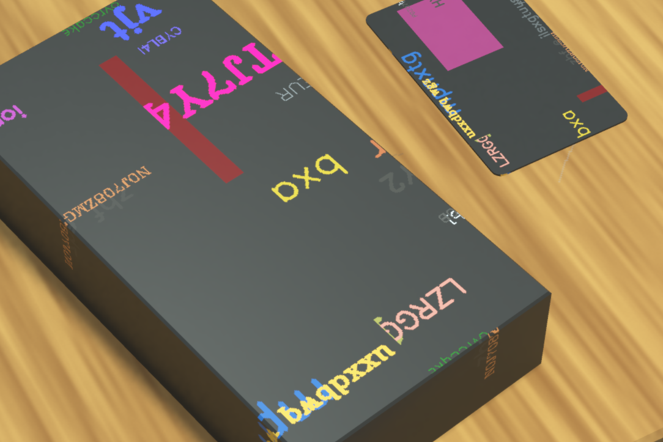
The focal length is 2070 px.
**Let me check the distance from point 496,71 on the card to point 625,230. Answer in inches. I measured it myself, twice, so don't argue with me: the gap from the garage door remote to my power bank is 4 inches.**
The segment joining point 496,71 on the card and point 625,230 has a length of 3.1 inches.

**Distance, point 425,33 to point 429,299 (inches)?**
Measured point to point, point 425,33 and point 429,299 are 5.9 inches apart.

